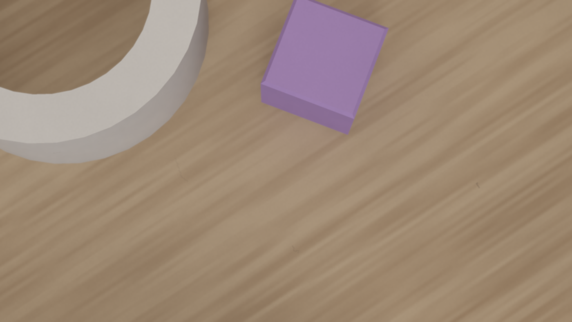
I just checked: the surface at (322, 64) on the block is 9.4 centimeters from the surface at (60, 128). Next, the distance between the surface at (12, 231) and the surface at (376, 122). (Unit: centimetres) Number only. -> 14.4
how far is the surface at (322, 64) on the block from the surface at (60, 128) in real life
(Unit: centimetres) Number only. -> 9.4
